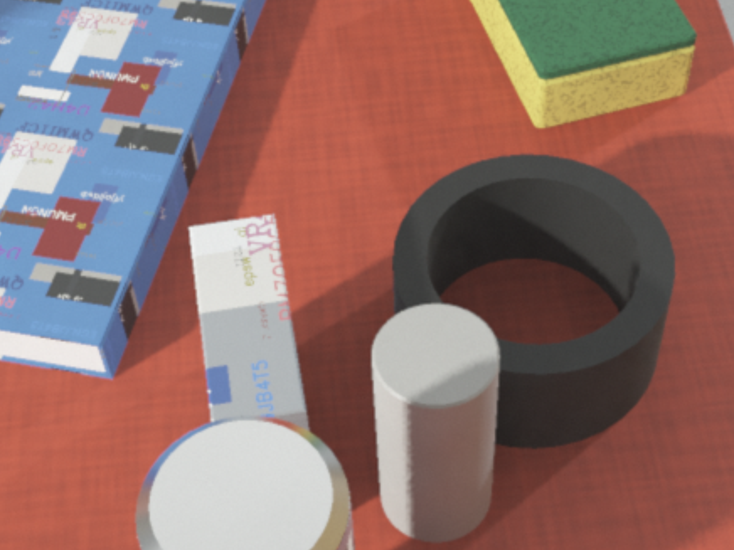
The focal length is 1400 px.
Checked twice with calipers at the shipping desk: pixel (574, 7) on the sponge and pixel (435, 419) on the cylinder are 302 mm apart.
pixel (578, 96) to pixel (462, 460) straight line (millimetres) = 256
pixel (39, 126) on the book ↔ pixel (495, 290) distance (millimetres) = 246
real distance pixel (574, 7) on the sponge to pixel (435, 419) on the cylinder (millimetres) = 302
